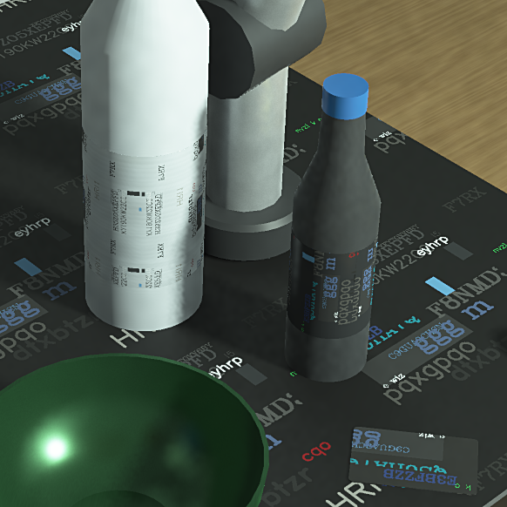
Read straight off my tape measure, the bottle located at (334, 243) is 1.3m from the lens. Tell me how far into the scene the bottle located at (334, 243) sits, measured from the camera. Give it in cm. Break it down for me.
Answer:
Distance from the camera = 130.0 cm (given)
There's nothing to calculate: the depth is 130.0 cm.
